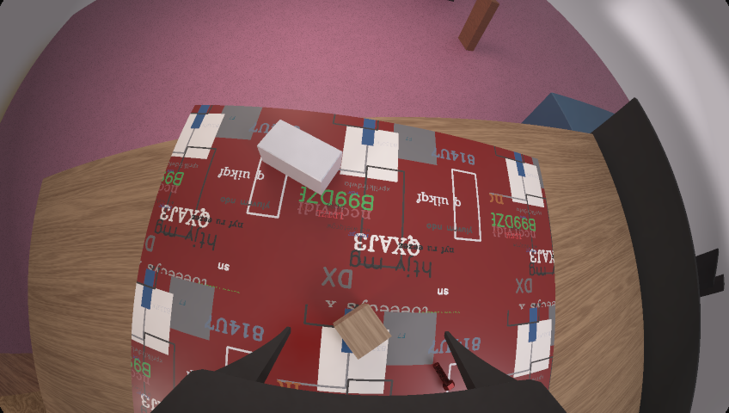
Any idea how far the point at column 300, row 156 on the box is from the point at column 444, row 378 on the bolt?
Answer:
22.3 cm
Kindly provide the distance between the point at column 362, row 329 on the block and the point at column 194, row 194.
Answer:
19.1 cm
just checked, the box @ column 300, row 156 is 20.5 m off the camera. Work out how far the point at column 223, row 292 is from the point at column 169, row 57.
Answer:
181.1 cm
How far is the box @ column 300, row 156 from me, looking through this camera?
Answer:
20.5 m can't be right. It looks like about 20.5 cm.
